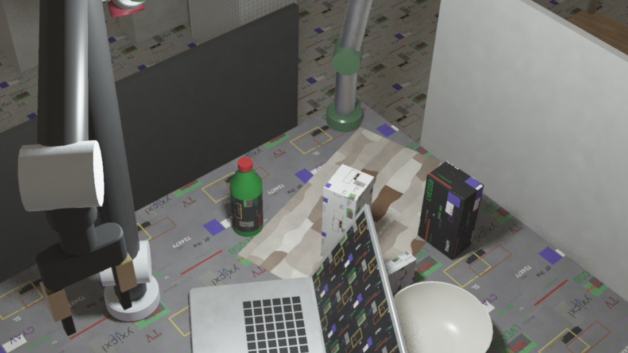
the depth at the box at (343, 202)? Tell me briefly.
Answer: I'd say 1664 mm.
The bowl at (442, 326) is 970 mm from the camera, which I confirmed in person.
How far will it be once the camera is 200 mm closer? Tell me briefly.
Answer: That would be 770 mm.
